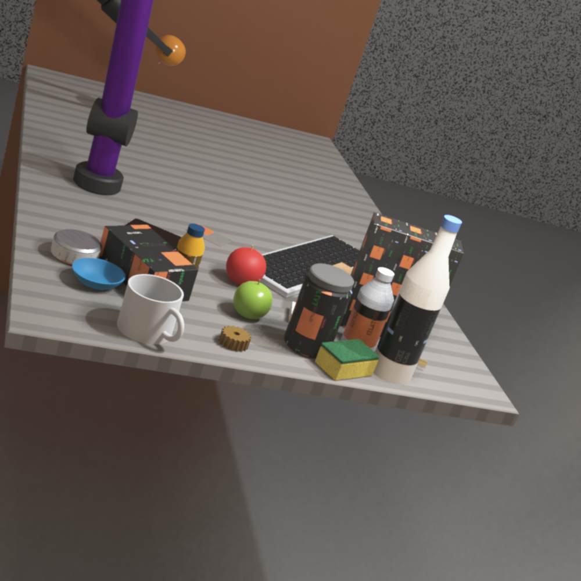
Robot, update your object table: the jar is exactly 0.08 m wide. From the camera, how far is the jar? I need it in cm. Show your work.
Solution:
Actual size ≈ 8.0 cm (from the question)
Edge pixels: (296, 302), (341, 319)
Apparent size = √((341 − 296)² + (319 − 302)²) = 48 px
Focal length ≈ 1010 px
Depth = focal length × actual size ÷ apparent size = 1010 × 8.0 ÷ 48 = 168.3 cm
